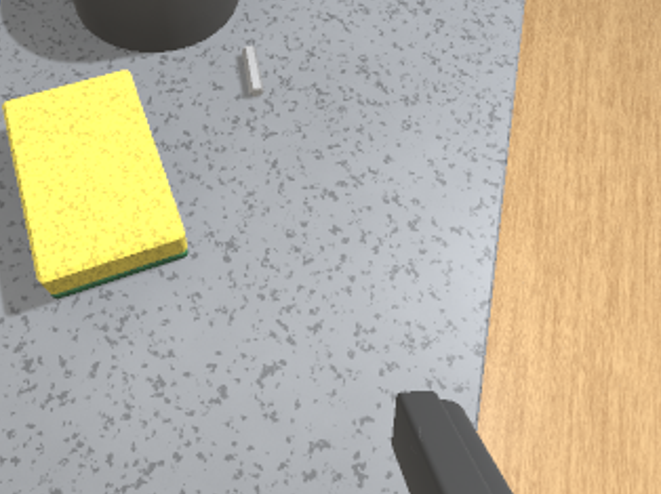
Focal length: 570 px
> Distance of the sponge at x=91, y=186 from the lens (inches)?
Estimated at 9.5 inches.
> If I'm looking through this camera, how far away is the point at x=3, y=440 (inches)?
It's 8.7 inches away.
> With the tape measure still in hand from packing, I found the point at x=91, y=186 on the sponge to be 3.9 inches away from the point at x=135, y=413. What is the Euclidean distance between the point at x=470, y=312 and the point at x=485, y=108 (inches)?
I get 4.6 inches.
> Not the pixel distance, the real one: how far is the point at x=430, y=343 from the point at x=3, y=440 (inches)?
Straight line: 7.2 inches.
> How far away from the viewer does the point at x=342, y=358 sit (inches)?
The depth is 10.2 inches.
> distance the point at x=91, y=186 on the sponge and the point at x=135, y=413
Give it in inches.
Using the given value, 3.9 inches.
